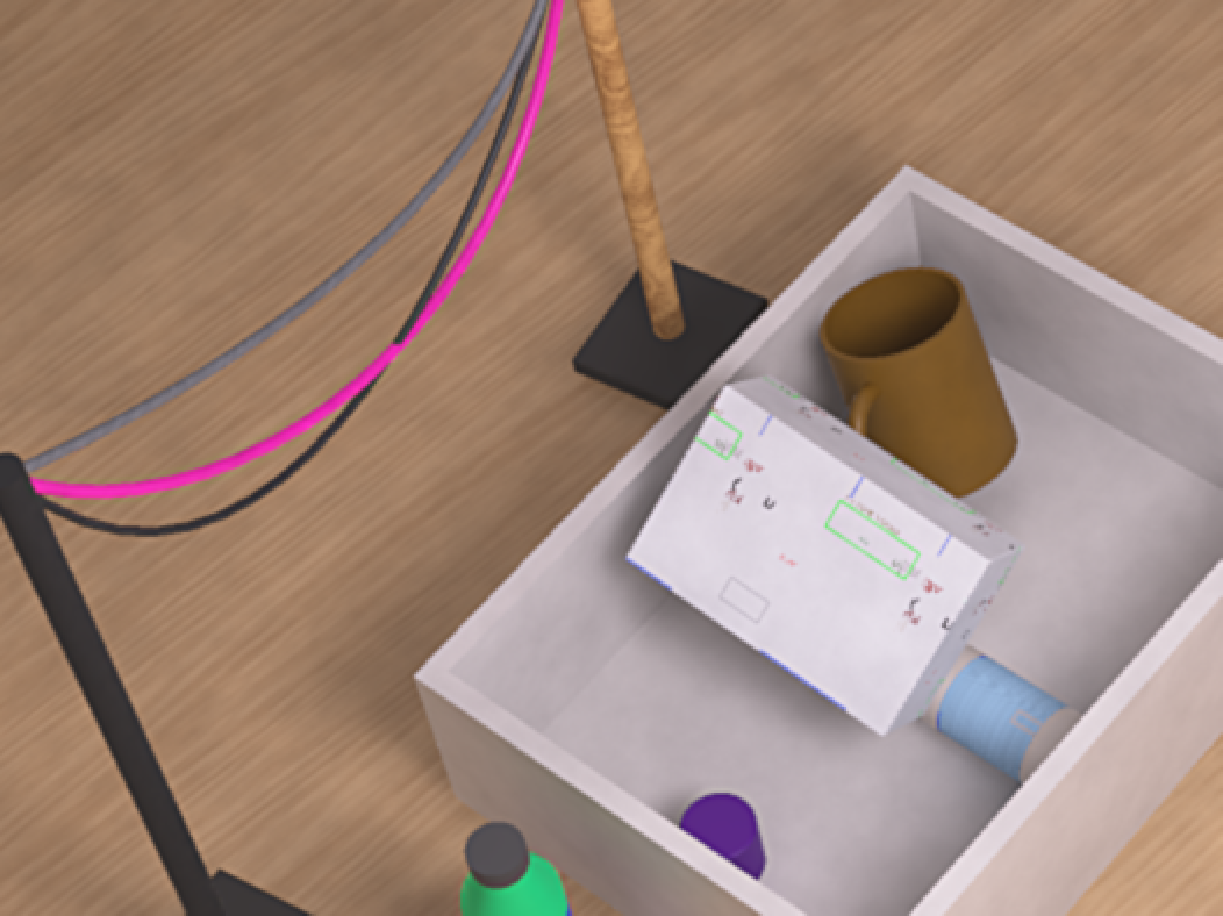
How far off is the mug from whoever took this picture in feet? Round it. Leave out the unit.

7

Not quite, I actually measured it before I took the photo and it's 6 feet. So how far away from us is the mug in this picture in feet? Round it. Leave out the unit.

6

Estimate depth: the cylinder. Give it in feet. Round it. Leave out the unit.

6

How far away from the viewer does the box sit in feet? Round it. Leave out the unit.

6

